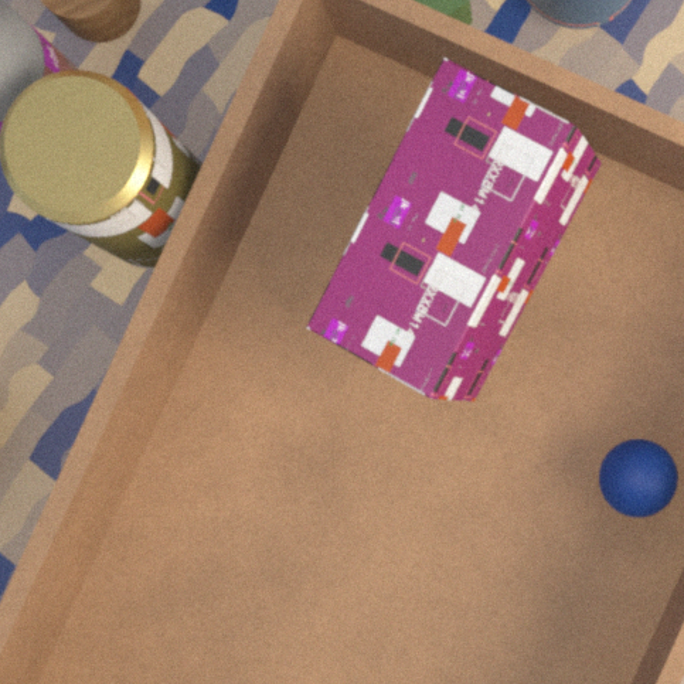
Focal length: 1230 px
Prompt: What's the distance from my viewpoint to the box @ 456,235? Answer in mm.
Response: 508

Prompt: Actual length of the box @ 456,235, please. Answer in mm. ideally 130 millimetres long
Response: 125

